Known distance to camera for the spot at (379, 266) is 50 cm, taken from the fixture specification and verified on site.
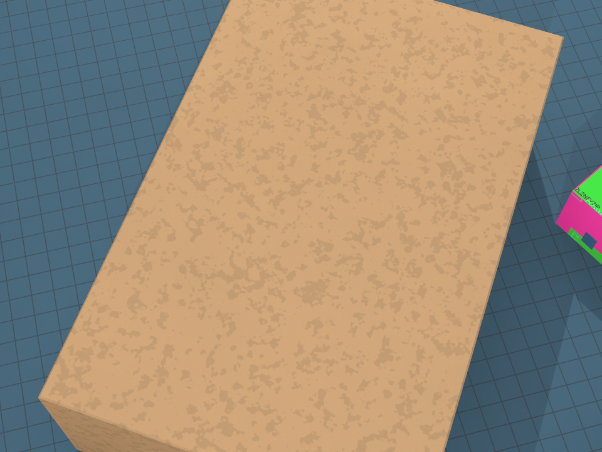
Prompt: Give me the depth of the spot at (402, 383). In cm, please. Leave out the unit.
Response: 47.3

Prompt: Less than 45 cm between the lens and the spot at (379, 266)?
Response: no

